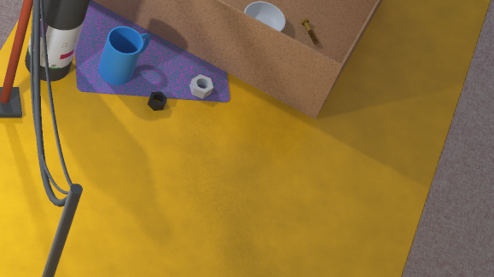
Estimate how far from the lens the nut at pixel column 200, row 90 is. about 3.1 m
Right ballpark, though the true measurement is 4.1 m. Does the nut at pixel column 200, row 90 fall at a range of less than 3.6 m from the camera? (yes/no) no
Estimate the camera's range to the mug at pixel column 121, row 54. about 4 m
